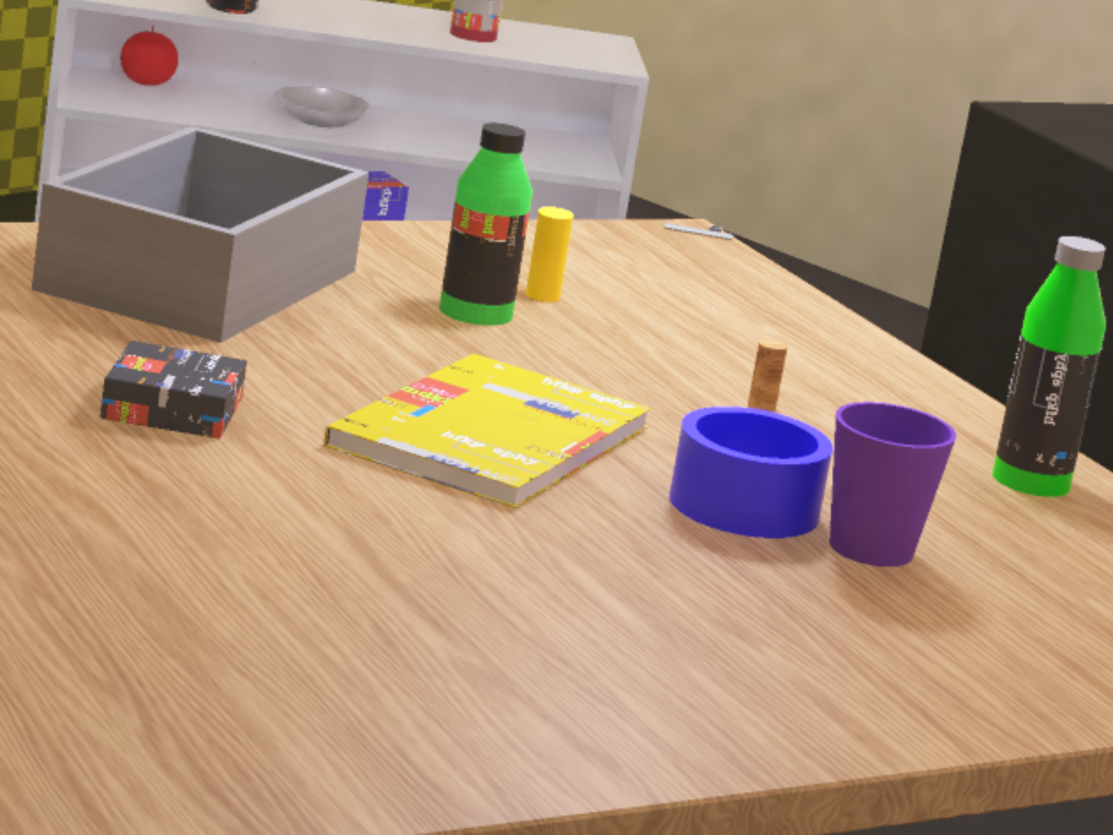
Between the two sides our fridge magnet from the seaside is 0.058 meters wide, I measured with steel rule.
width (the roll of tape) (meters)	0.09
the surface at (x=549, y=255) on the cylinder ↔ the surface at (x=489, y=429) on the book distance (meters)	0.32
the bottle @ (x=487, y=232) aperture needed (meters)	0.05
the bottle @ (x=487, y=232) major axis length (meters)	0.14
